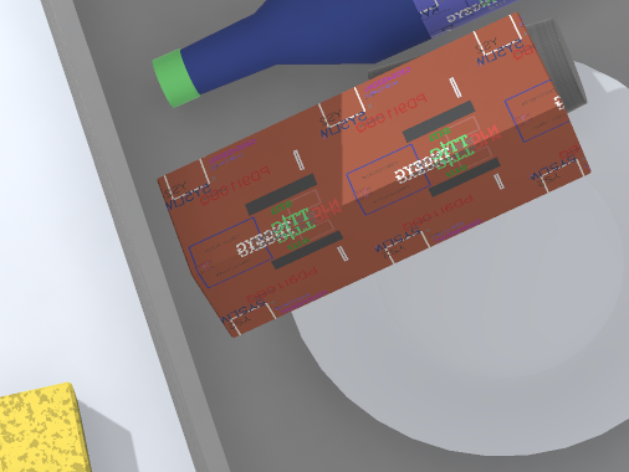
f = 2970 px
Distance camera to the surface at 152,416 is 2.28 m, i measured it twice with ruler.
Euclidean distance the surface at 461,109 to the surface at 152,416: 0.36 m
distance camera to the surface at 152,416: 2.28 m
